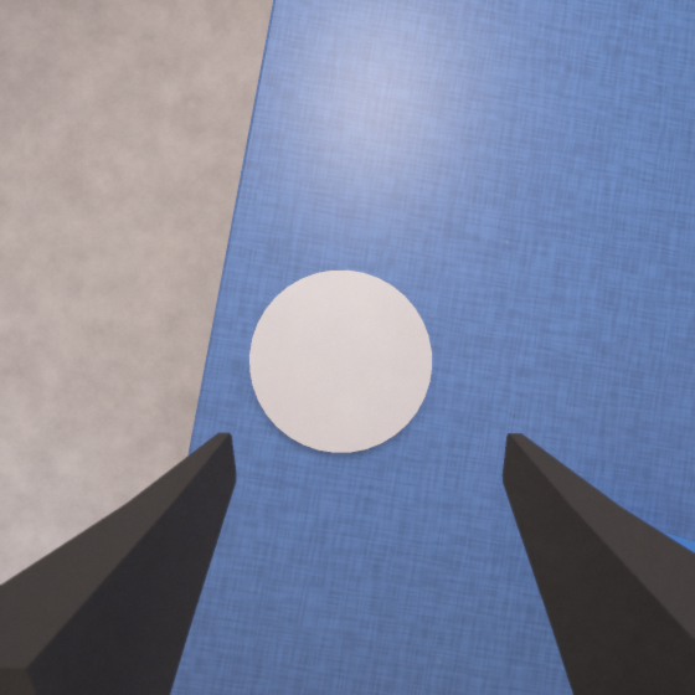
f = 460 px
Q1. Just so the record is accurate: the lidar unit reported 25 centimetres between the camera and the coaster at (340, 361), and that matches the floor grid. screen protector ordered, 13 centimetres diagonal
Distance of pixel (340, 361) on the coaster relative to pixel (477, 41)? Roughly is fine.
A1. about 20 centimetres

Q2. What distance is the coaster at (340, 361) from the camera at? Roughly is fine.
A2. 25 centimetres

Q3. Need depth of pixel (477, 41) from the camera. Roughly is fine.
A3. about 26 centimetres

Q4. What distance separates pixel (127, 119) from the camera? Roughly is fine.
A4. about 93 centimetres

